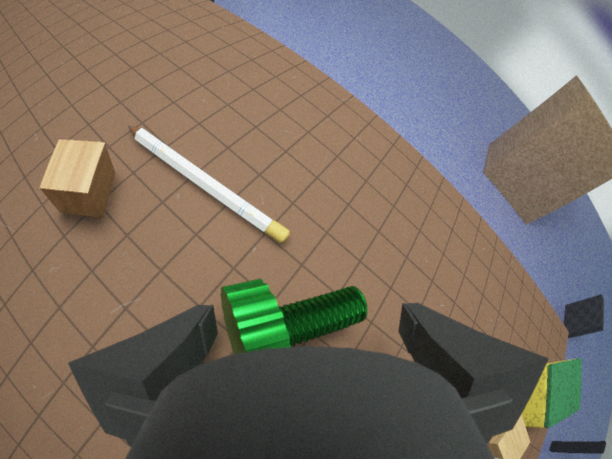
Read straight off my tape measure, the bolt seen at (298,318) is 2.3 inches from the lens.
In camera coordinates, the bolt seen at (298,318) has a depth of 2.3 inches.
